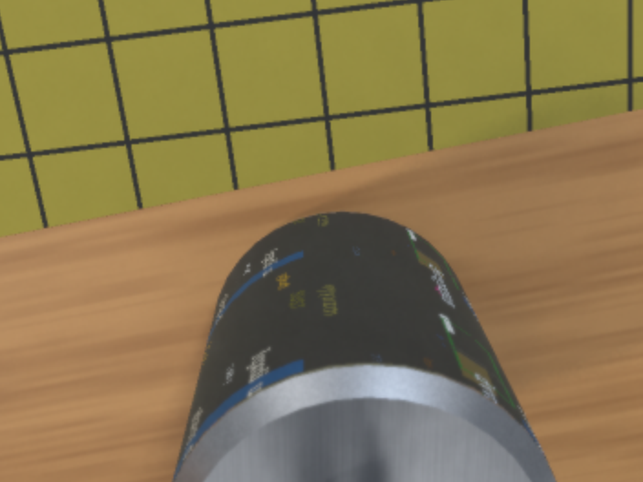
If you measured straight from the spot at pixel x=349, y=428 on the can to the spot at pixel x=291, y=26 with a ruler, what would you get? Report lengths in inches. 4.9
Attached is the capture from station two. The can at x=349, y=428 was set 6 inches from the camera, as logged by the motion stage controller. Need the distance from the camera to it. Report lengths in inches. 6
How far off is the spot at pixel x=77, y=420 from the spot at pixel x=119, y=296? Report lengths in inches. 1.7
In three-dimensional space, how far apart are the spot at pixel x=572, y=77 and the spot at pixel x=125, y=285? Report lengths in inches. 5.3
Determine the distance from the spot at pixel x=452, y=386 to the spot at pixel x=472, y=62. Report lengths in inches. 4.6
